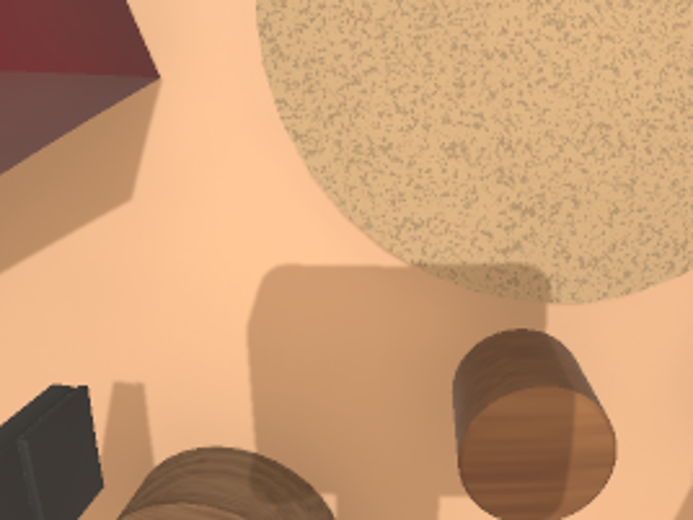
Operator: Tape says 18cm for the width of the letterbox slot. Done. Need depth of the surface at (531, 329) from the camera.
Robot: 11.4cm
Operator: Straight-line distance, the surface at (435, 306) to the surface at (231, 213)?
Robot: 3.6cm
